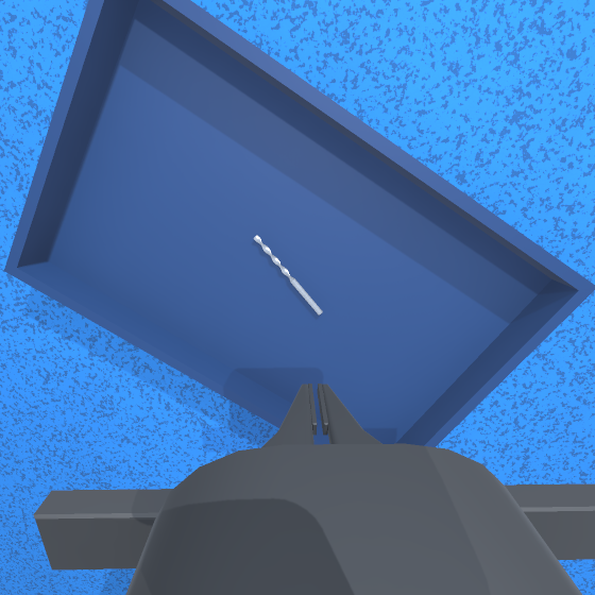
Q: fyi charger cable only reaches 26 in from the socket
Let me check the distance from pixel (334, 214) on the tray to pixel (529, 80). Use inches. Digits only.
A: 4.3
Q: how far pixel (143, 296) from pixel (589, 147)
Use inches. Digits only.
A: 9.9
